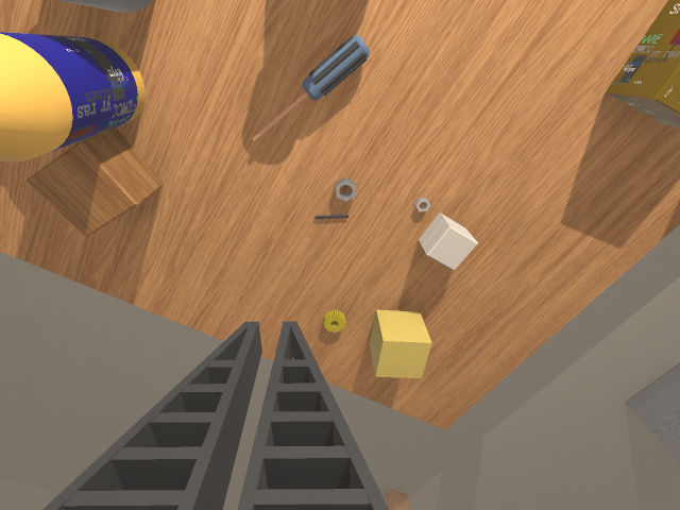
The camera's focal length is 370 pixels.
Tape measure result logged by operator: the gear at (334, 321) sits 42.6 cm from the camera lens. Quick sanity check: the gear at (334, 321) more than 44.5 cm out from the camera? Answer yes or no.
no
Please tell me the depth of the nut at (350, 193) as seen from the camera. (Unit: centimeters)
about 34.5 cm
